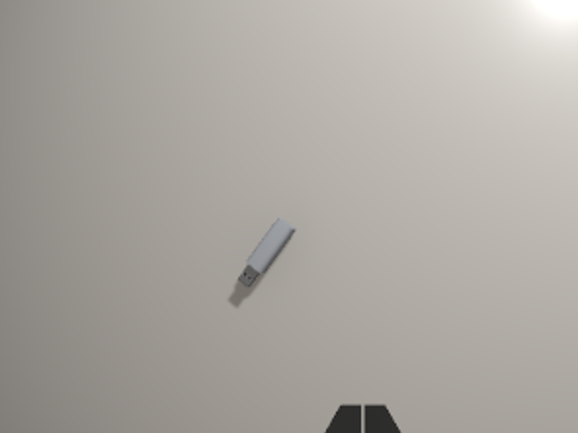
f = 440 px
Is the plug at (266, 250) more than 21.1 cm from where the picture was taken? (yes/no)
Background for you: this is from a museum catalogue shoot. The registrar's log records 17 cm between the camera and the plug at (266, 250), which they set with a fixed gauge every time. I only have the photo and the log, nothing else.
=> no
